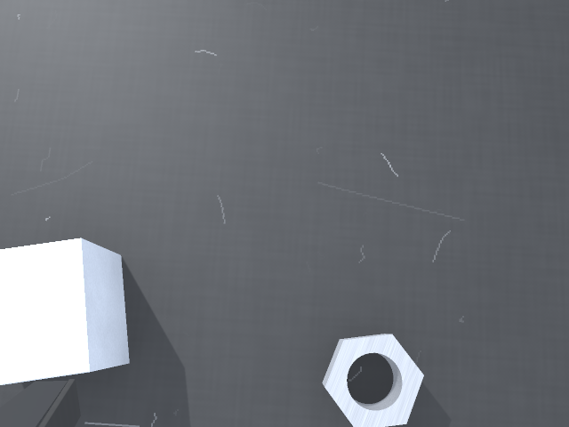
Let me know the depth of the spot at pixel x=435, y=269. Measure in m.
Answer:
Roughly 0.221m.
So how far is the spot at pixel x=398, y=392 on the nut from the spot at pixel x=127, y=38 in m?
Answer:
Roughly 0.193m.
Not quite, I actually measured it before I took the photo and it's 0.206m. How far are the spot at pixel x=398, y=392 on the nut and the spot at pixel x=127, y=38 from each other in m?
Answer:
0.206m.
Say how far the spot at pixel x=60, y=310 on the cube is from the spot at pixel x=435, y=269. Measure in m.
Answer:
Roughly 0.154m.
